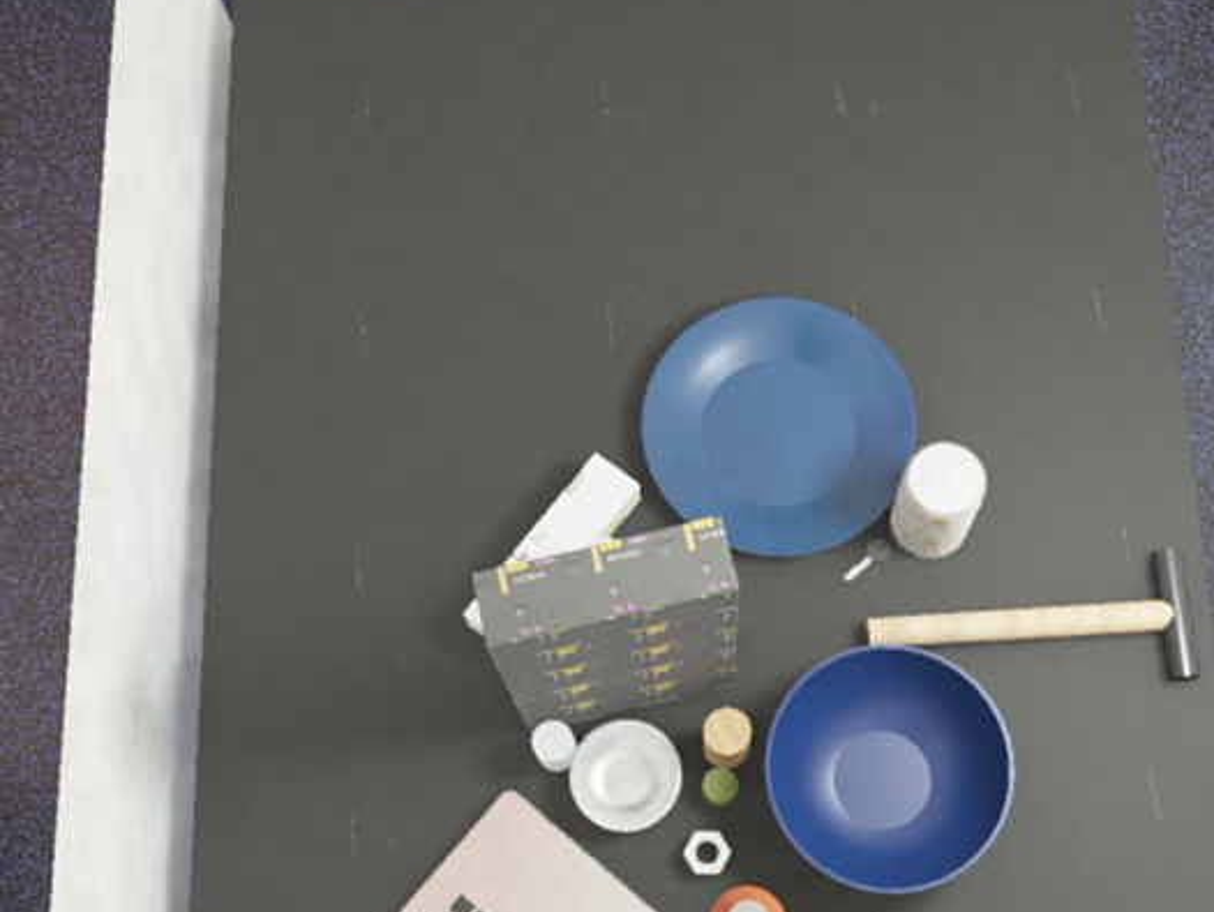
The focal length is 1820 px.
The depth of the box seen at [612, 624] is 4.1 feet.
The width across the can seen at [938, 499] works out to 0.2 feet.
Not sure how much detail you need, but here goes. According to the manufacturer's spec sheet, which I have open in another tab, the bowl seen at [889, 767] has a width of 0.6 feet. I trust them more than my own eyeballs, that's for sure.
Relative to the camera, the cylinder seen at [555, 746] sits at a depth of 4.5 feet.
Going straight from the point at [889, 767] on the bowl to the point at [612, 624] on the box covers 1.1 feet.
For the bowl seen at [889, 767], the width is 0.6 feet.
